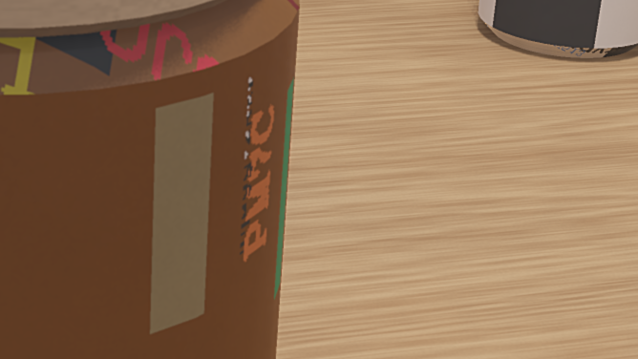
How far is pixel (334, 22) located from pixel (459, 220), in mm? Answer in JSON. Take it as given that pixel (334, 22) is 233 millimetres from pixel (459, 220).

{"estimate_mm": 233}

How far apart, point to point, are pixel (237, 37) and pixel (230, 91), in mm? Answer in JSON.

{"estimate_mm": 9}

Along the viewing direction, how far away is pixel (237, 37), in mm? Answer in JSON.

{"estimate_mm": 262}

